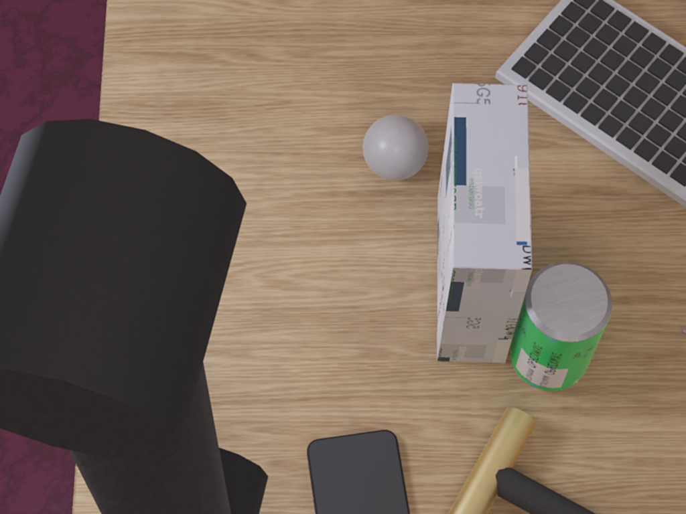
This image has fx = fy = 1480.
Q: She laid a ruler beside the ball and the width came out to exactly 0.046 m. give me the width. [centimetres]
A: 4.6 cm
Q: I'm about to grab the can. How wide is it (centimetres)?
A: approximately 5.2 cm
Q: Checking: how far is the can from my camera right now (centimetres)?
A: approximately 92.1 cm
